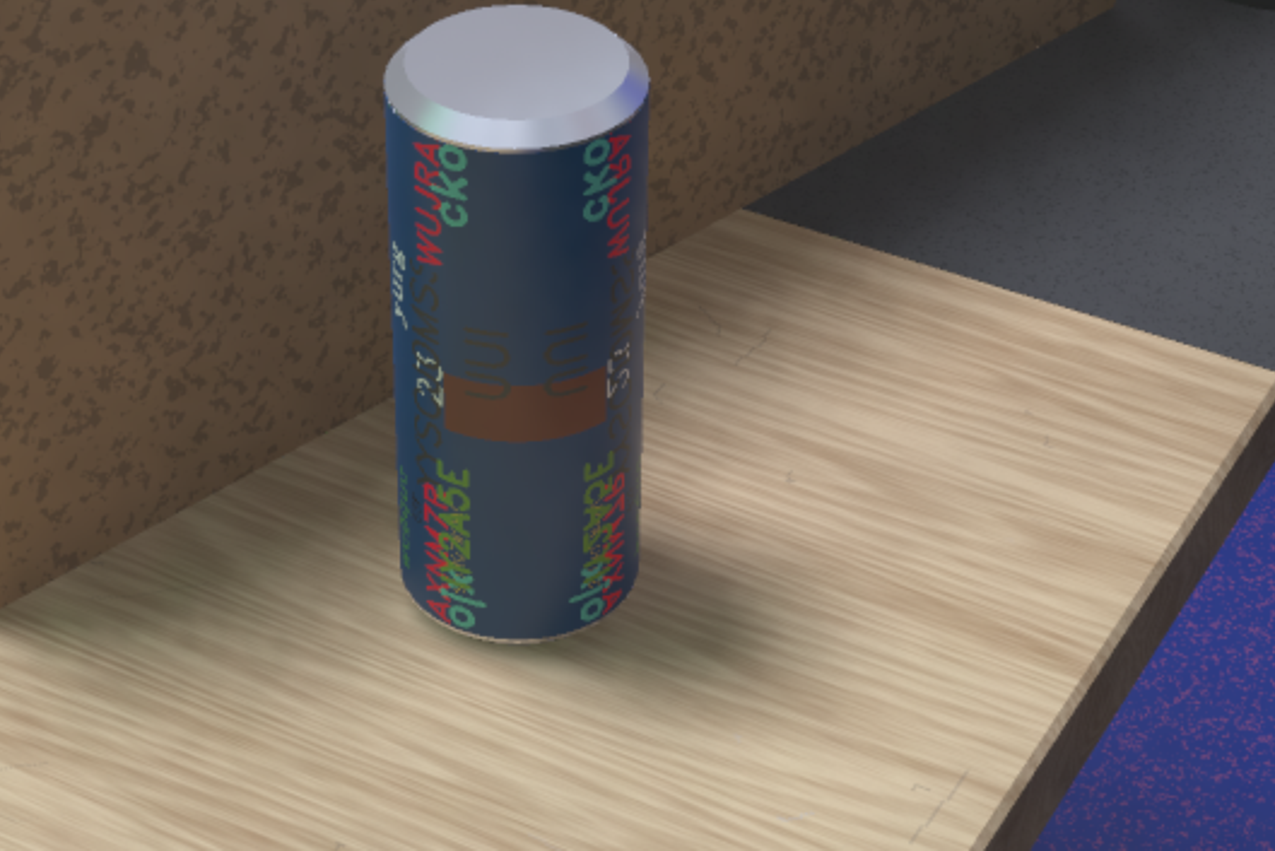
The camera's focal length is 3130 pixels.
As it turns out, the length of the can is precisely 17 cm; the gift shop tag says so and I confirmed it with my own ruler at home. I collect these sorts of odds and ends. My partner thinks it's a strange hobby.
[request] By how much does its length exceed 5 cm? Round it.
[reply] 12 cm
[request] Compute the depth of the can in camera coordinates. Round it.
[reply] approx. 77 cm
